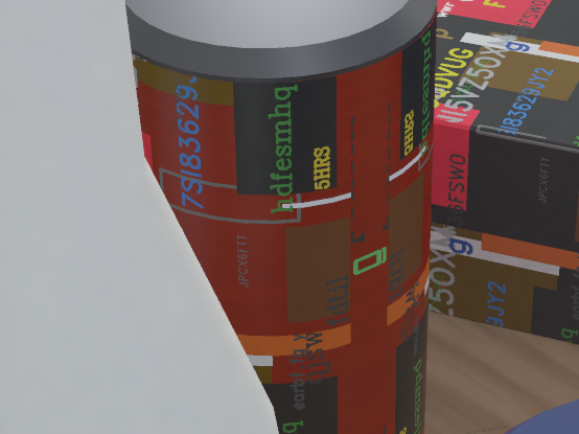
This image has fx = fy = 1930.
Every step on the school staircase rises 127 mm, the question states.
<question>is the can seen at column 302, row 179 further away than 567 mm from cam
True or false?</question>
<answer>False.</answer>
